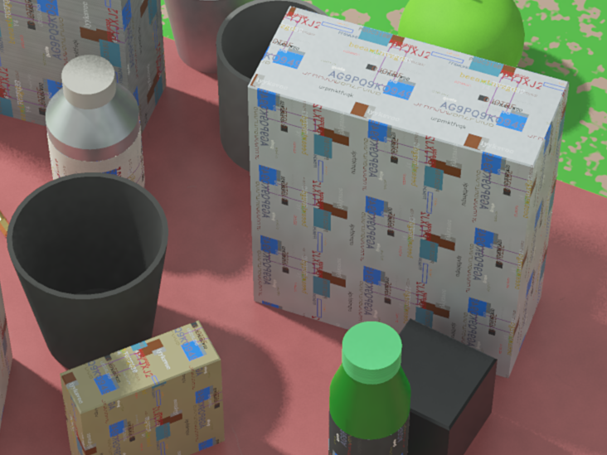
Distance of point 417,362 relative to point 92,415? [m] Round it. 0.2 m
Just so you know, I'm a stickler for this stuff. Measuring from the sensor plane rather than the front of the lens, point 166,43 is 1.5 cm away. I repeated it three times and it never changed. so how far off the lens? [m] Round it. That 1.5 cm doesn't fit this picture. I'd estimate 1.5 m.
